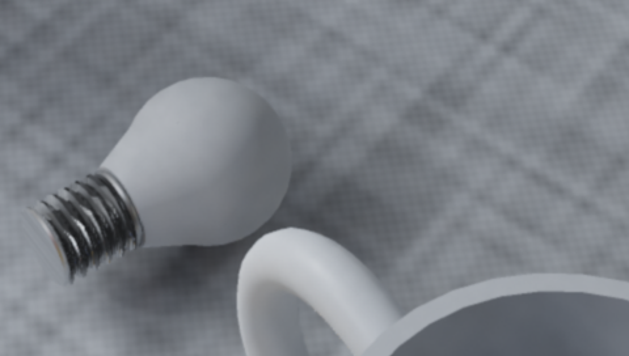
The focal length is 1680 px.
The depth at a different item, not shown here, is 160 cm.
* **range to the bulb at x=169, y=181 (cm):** 30.7
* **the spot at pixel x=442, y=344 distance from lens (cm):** 23.7
